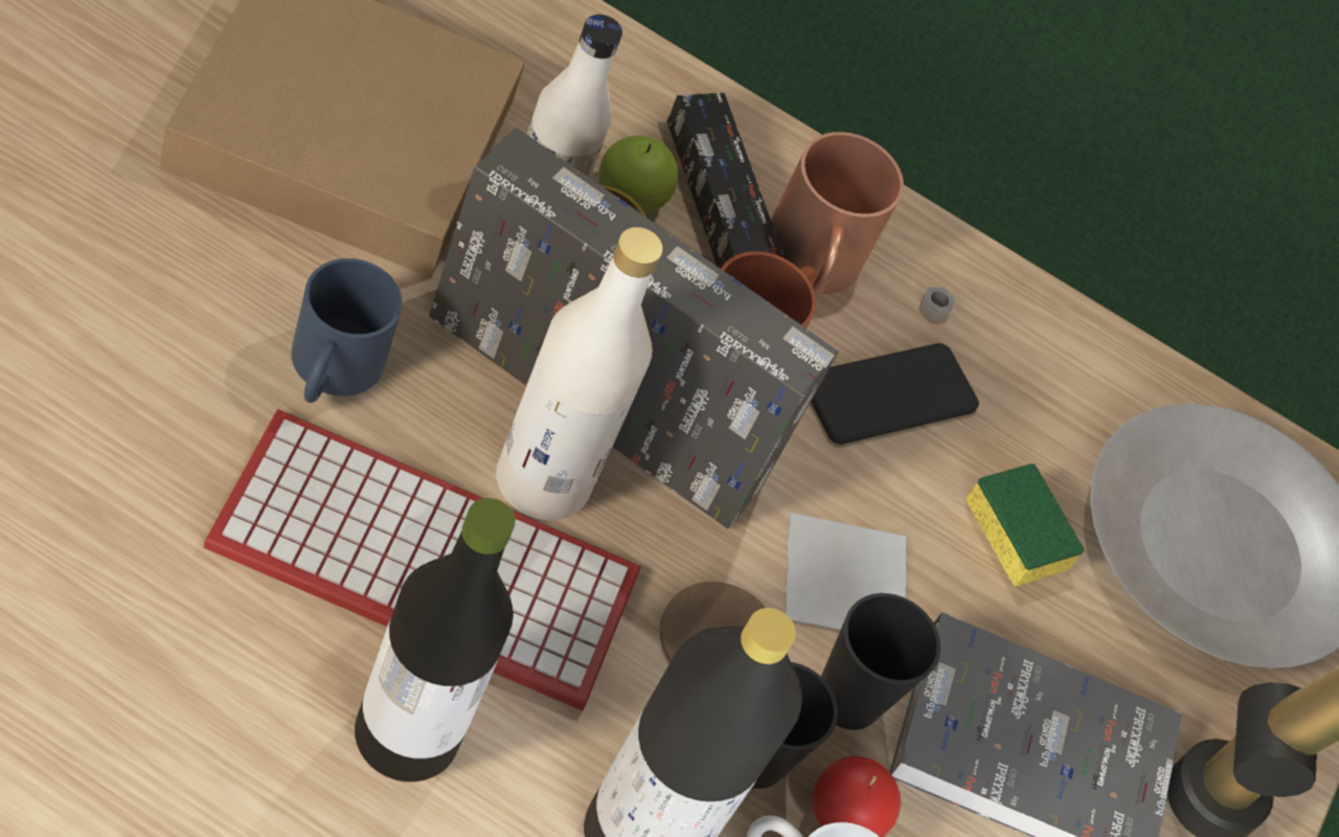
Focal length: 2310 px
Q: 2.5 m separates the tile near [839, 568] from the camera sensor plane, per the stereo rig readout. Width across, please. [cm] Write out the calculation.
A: Depth ≈ 250.0 cm, as given
Opposite edges: (787, 566), (905, 589)
Size in pixels = √((905 - 787)² + (589 - 566)²) = 120 px
Physical size = depth × size in pixels / focal length = 250.0 × 120 / 2310 = 13.0 cm
